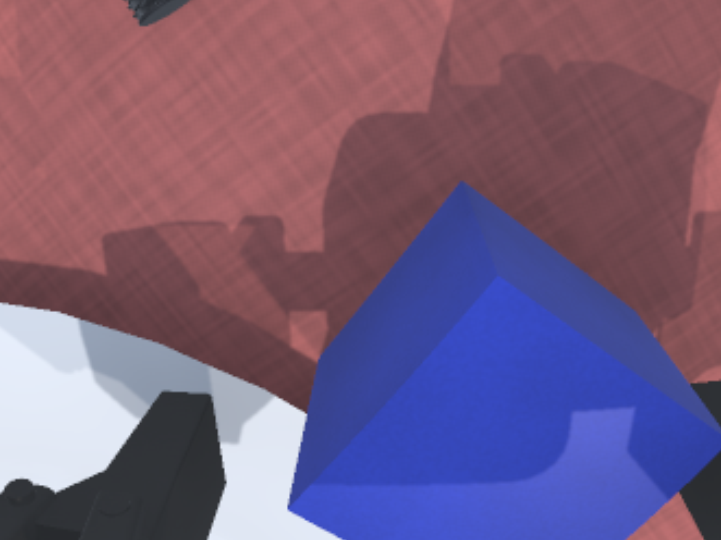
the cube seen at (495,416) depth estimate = 86 mm
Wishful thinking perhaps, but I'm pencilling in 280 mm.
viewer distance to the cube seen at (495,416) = 86 mm
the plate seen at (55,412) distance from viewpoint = 134 mm
